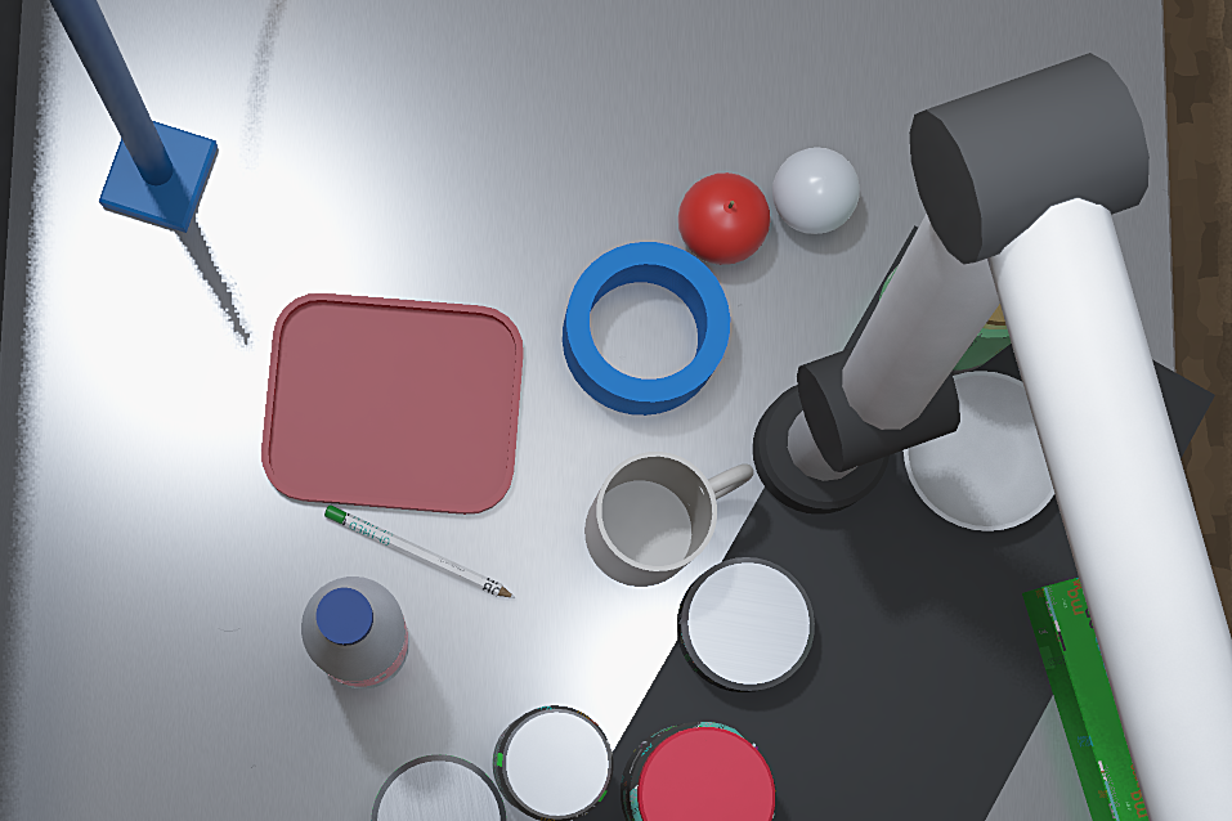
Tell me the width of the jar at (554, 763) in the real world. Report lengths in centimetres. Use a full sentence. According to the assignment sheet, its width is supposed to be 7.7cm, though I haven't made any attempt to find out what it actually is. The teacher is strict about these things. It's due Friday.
In reality, the jar at (554, 763) is 6.6cm wide.
